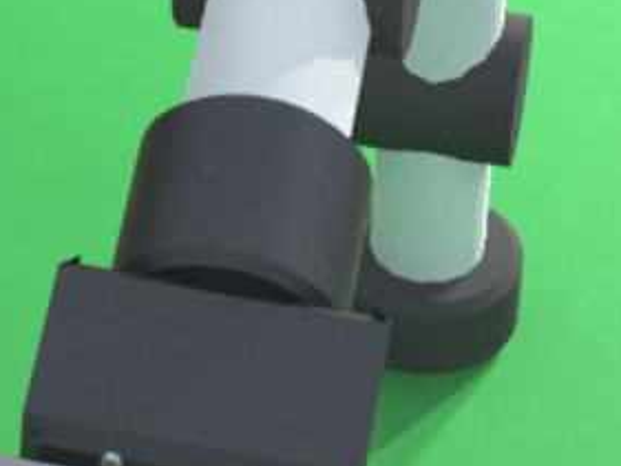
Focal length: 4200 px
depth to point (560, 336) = 1.51 metres
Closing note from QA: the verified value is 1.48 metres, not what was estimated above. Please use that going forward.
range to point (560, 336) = 1.48 metres
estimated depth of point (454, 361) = 1.46 metres
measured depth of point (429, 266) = 1.44 metres
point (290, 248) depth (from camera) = 0.93 metres
